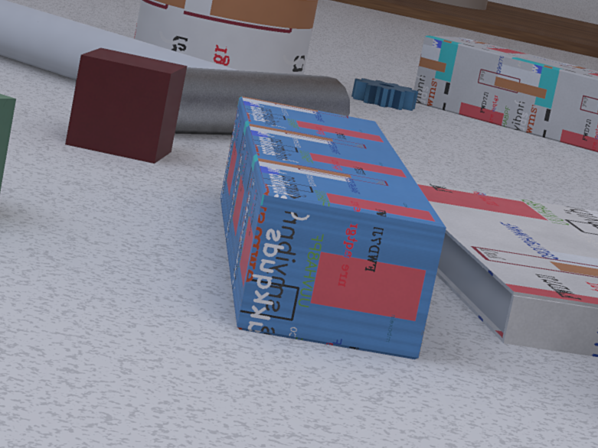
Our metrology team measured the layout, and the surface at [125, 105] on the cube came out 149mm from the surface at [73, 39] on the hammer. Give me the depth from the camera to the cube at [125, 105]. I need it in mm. 643mm.
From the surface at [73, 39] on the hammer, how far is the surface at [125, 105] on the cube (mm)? It comes to 149mm.
